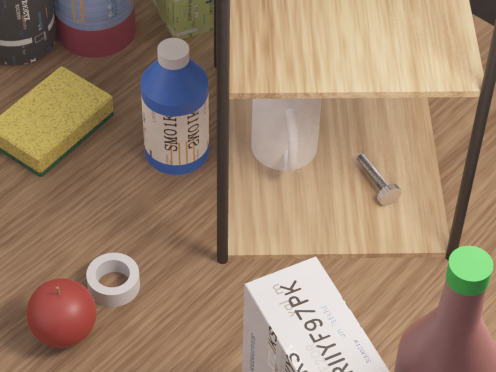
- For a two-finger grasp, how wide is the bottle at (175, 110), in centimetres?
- My estimate is 6 cm.
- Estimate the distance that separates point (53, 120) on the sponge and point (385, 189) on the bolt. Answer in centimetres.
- 34 cm or so.
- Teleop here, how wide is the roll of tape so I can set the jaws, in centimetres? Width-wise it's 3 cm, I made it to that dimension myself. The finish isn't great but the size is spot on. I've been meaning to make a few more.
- 3 cm wide.
